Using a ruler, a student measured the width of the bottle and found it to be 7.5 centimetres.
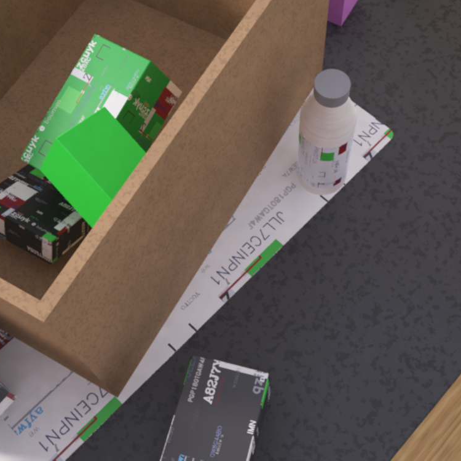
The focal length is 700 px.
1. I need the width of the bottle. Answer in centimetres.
7.5 centimetres
